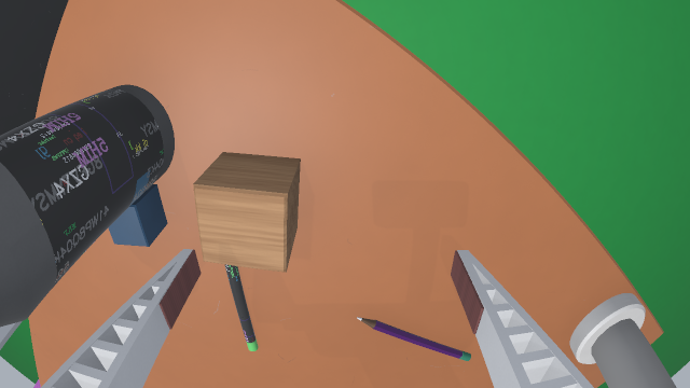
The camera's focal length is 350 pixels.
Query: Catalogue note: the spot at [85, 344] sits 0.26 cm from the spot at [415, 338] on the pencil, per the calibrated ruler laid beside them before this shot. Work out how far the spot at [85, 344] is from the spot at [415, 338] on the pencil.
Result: That 0.26 cm doesn't fit this picture. I'd estimate 23.9 cm.
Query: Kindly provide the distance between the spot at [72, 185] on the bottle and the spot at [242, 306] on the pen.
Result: Approximately 16.7 cm.
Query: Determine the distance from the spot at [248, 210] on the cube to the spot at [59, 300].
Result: Roughly 31 cm in a straight line.
